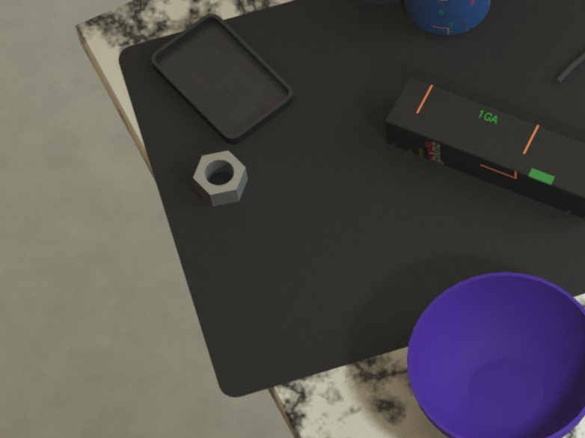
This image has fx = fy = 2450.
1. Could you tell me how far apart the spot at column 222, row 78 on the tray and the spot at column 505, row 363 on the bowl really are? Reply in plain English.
The segment joining the spot at column 222, row 78 on the tray and the spot at column 505, row 363 on the bowl has a length of 36 cm.
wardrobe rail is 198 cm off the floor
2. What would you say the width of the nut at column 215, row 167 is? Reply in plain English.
In reality, the nut at column 215, row 167 is 4 cm wide.
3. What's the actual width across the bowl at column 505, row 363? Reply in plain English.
The bowl at column 505, row 363 has a width of 15 cm.
